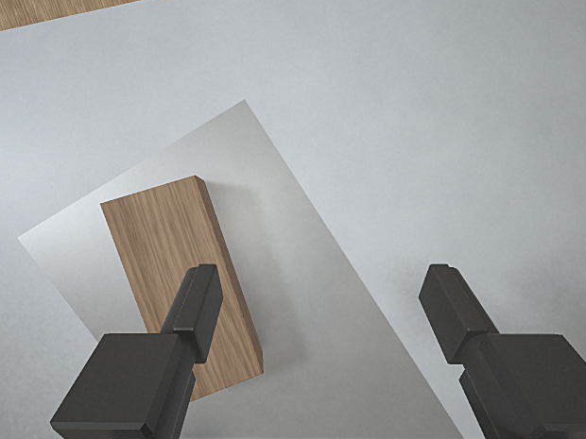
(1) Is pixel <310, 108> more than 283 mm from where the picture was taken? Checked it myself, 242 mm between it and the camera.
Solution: Nope.
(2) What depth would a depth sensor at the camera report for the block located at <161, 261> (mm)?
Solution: Around 195 mm.
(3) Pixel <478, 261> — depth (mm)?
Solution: Around 265 mm.
